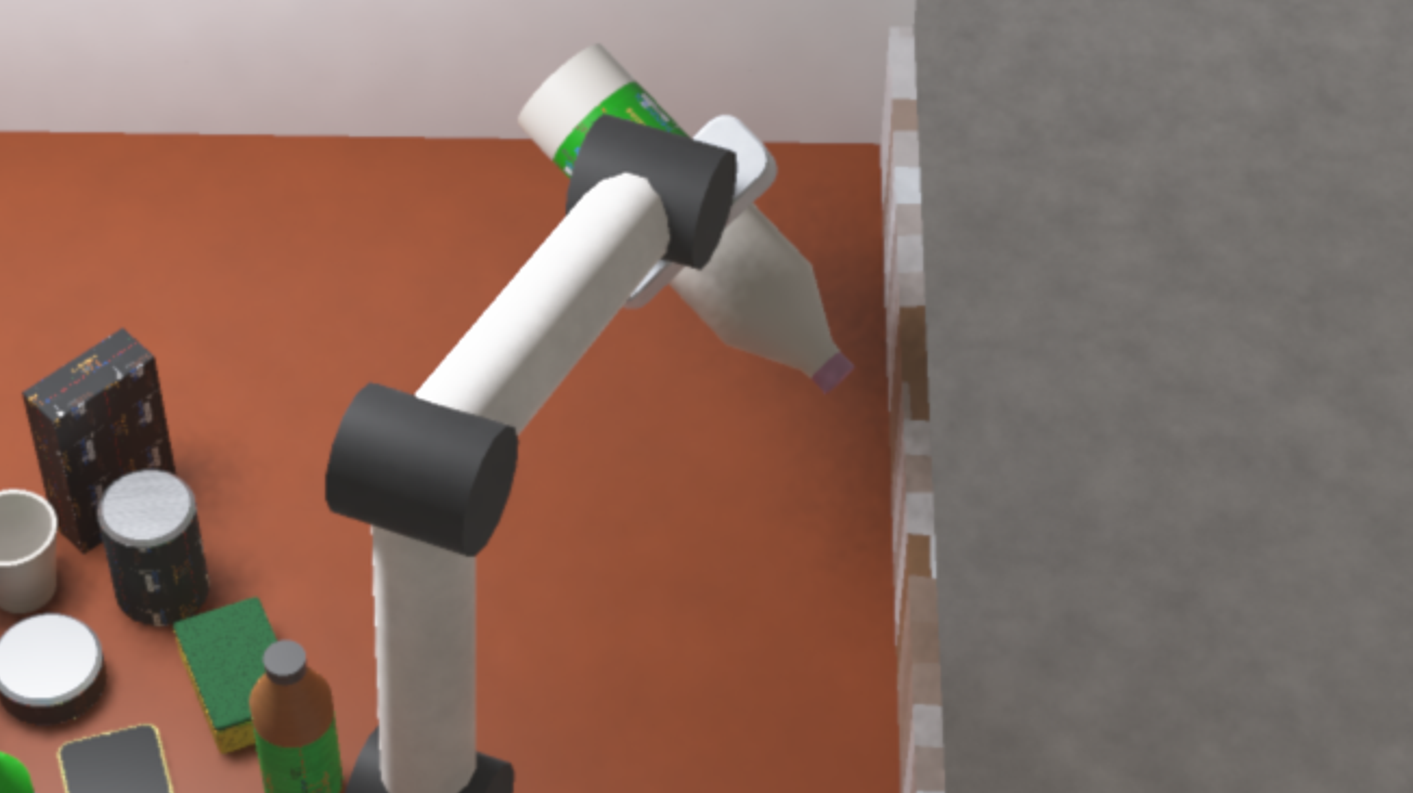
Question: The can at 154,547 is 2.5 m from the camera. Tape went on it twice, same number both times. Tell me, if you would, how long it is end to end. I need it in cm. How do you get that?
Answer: Depth = 250.0 cm (given)
Opposite edges: (139, 473), (169, 624)
Size in pixels = √((169 - 139)² + (624 - 473)²) = 154 px
Focal length ≈ 3250 px
Actual size = depth × size in pixels / focal length = 250.0 × 154 / 3250 = 11.8 cm
